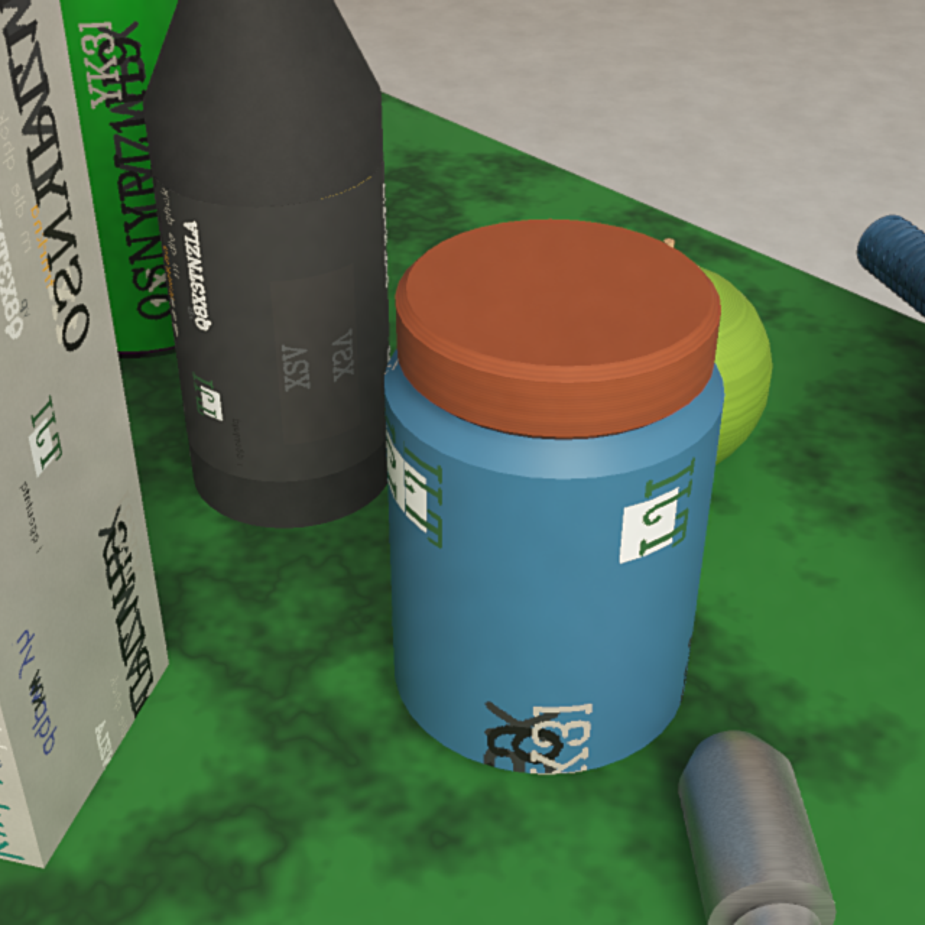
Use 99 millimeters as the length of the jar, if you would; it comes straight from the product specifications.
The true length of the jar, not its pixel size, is 99 millimeters.
